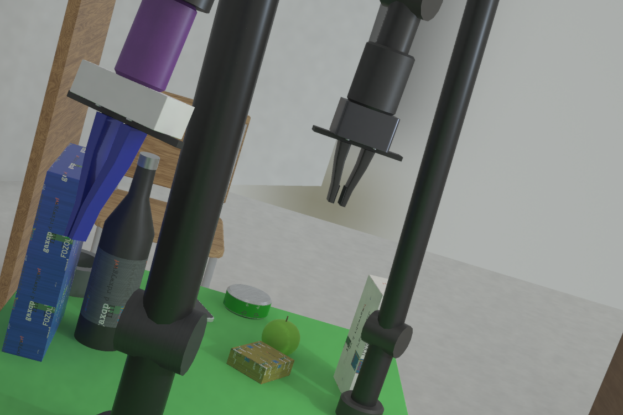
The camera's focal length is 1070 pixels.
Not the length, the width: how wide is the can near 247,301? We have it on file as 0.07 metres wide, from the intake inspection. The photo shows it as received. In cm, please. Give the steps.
Actual size = 7.0 cm (given)
No estimate is needed, so the answer is 7.0 cm.
